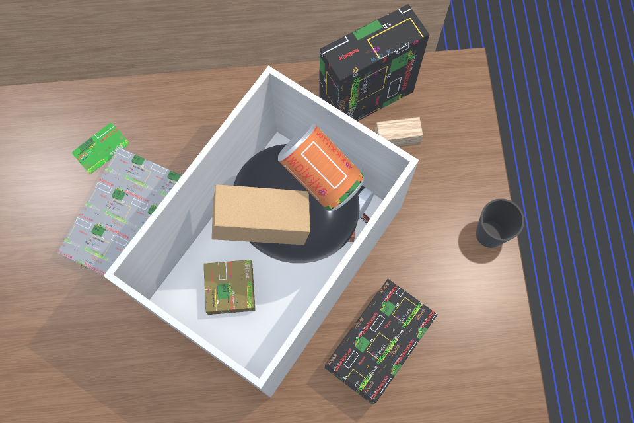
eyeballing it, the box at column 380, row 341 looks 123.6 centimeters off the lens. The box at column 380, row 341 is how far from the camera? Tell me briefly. 112.8 centimeters from the camera.
